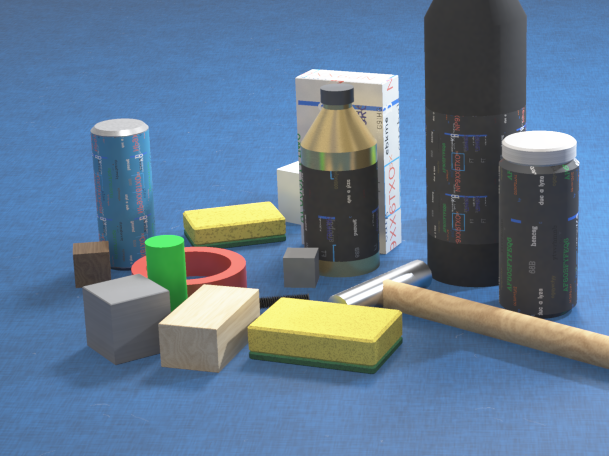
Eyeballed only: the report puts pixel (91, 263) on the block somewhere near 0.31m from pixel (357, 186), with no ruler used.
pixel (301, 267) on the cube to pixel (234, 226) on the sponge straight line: 0.13m.
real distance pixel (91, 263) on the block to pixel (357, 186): 0.25m.
